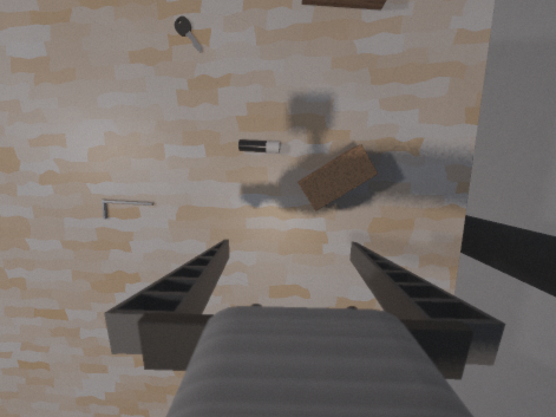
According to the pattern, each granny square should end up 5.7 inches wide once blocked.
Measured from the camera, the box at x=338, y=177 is 9.4 inches away.
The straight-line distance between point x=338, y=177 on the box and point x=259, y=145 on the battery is 4 inches.
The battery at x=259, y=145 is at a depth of 10.6 inches.
